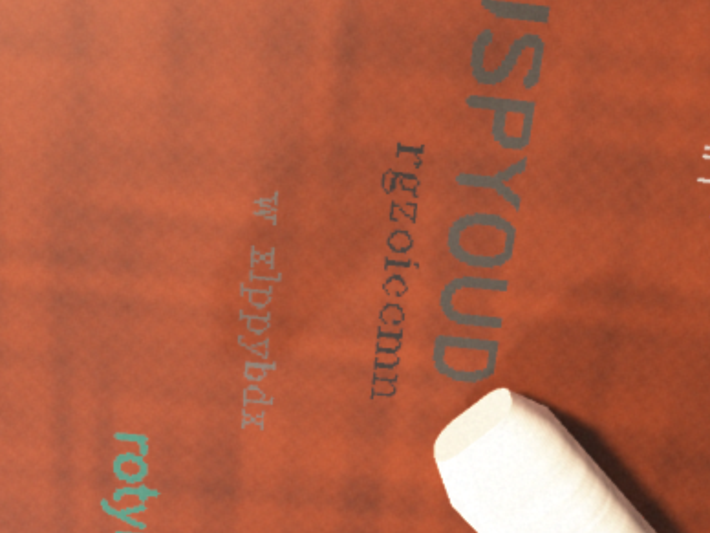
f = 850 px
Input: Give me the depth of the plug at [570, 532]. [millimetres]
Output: approximately 106 millimeters
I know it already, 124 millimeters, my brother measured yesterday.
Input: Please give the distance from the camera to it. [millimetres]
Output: 124 millimeters
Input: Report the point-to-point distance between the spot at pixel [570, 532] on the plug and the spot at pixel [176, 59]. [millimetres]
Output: approximately 90 millimeters
